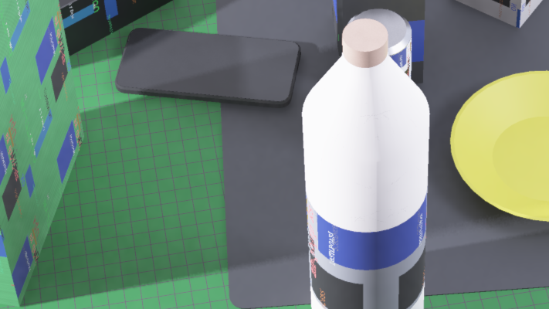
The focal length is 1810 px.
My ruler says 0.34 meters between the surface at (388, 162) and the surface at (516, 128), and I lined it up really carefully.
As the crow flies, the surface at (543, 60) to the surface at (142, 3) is 0.37 meters.
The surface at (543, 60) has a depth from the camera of 1.61 meters.
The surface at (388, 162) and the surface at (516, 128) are 0.34 meters apart.
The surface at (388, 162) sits 1.24 meters from the camera.
